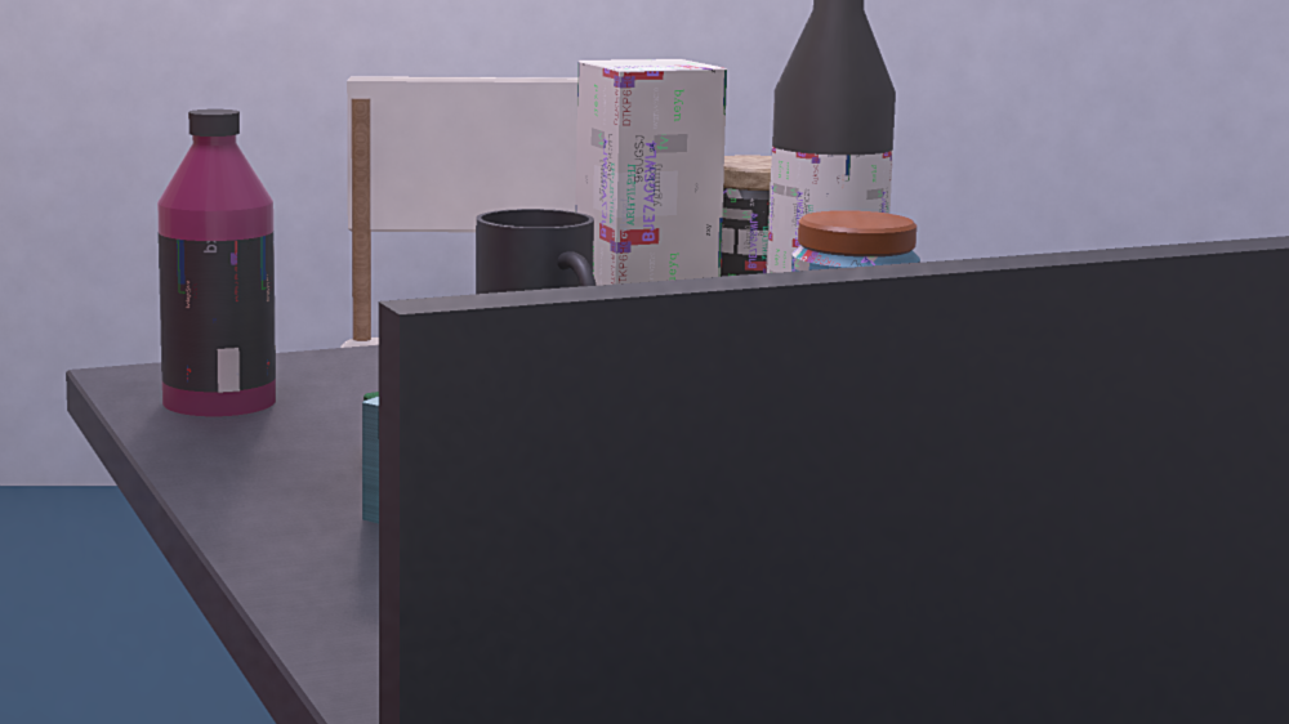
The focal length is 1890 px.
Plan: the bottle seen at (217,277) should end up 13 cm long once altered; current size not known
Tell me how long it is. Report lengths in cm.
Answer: 18
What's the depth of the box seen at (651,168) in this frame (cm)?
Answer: 122
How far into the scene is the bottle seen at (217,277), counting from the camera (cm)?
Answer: 111
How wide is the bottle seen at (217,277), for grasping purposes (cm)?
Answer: 7
